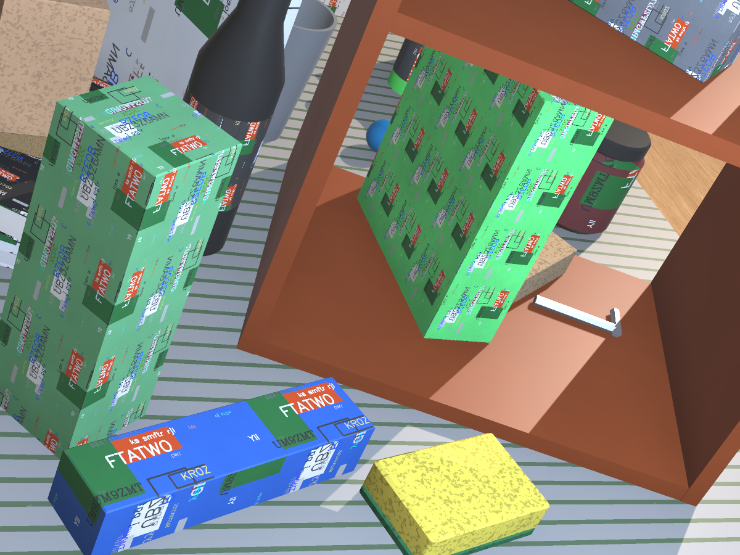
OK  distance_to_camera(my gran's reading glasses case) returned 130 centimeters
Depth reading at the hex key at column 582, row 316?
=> 97.5 centimeters.
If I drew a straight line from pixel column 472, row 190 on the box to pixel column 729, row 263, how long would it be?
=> The distance is about 21.8 centimeters.
